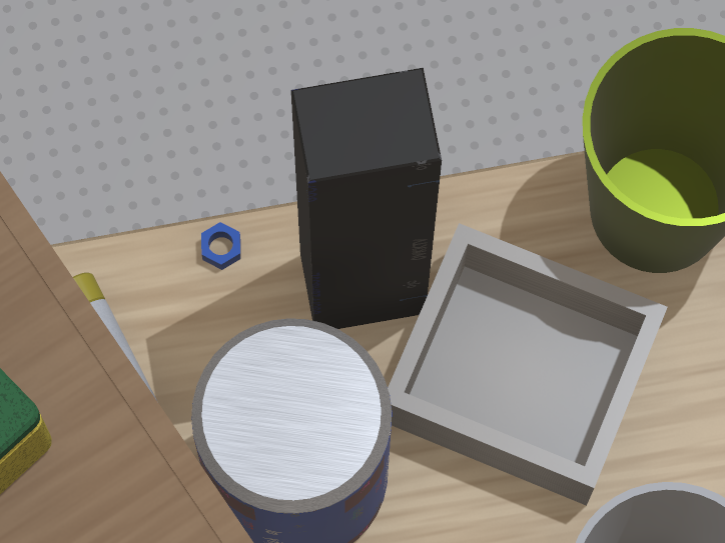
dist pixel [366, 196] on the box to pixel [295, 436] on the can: 9.9 cm
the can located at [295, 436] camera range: 97.6 cm
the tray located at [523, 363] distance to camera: 109.5 cm
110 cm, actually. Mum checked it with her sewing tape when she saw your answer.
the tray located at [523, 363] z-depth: 110 cm
